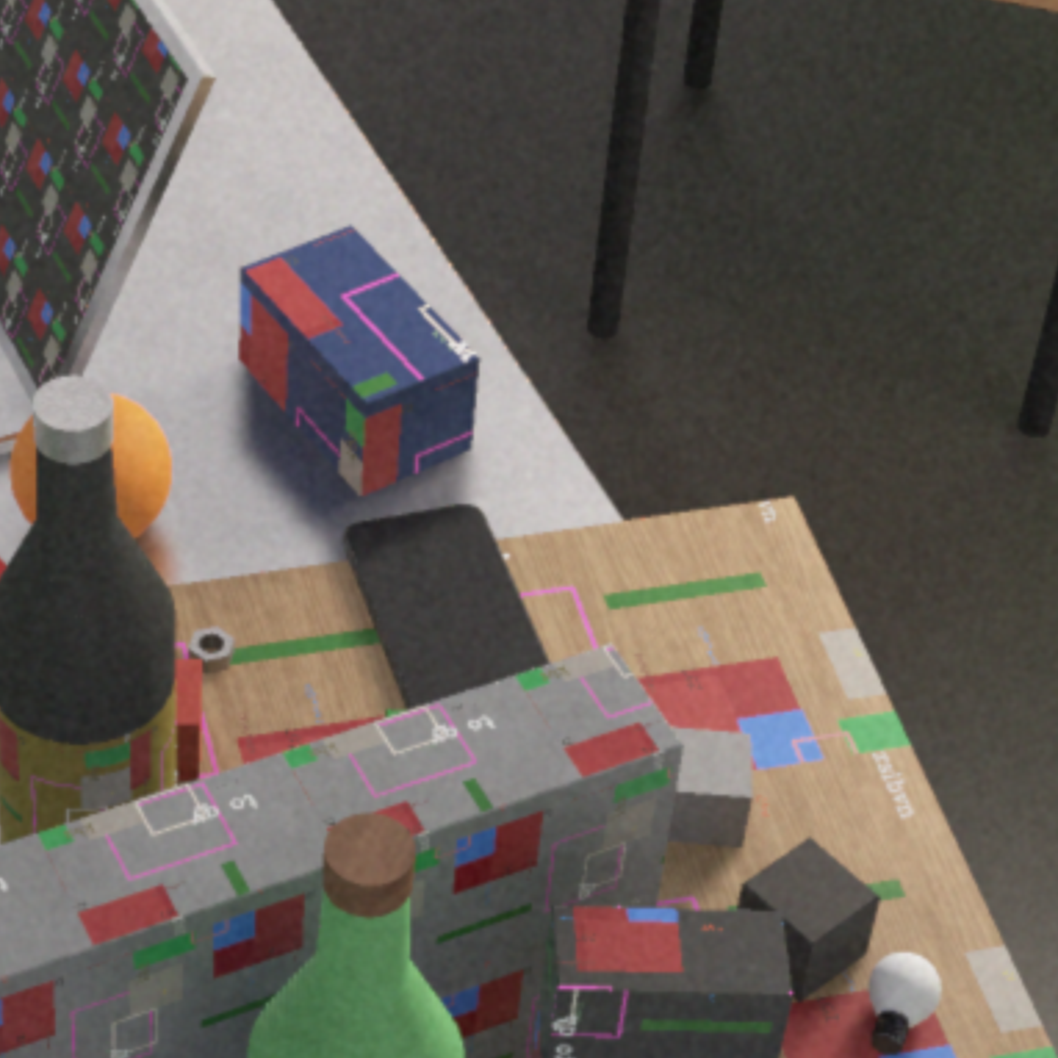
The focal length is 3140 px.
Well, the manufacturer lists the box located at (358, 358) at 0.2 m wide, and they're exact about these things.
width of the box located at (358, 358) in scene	0.2 m
